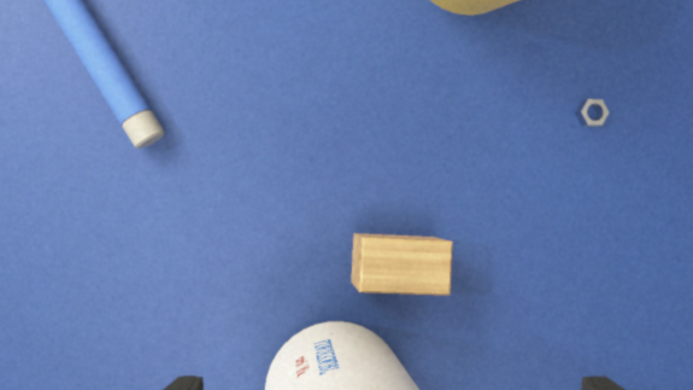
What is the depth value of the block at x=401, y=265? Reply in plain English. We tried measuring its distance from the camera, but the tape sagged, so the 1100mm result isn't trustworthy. Roughly 254mm from the viewpoint.
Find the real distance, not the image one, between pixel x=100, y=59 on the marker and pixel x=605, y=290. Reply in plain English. My estimate is 268mm.
